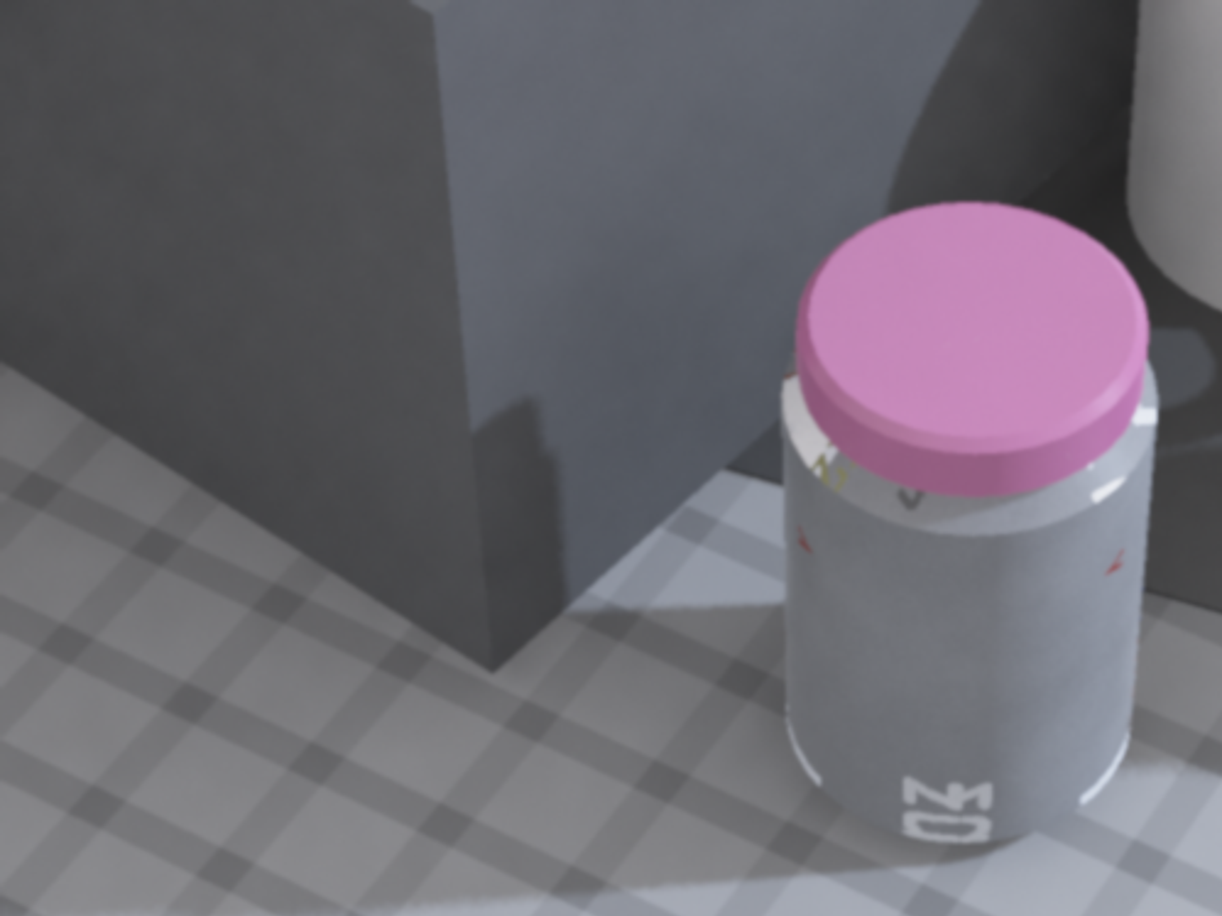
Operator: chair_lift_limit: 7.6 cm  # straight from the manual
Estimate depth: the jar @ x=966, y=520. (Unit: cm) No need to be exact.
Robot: About 75 cm from the camera.
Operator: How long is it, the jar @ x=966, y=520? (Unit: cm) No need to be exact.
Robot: That's around 12 cm.
